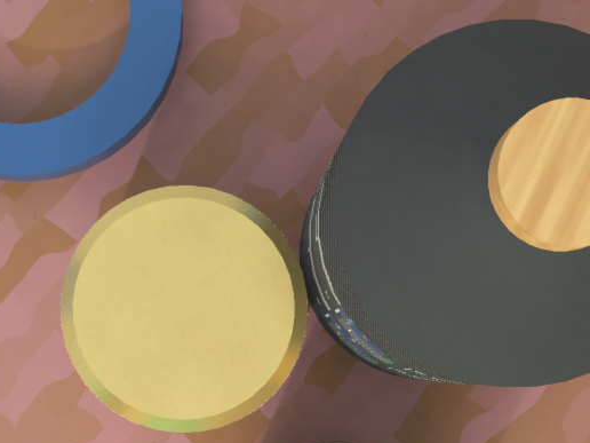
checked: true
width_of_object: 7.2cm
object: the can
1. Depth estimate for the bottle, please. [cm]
about 44cm
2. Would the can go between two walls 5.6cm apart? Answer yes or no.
no
